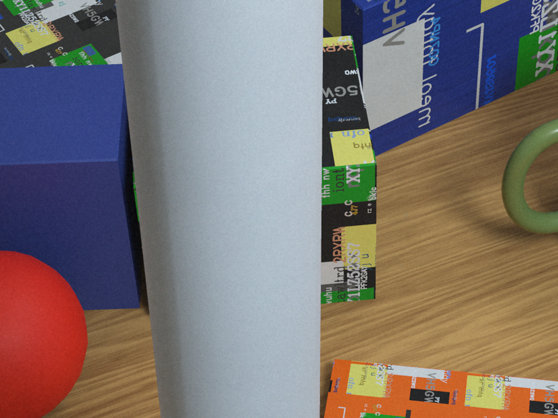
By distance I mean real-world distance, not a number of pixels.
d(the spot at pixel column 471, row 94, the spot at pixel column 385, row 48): 7.8 cm.
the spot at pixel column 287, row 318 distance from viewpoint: 38.9 cm.
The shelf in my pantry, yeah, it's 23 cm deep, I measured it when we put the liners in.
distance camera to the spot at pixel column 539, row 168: 80.8 cm.
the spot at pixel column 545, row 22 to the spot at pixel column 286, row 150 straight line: 50.2 cm.
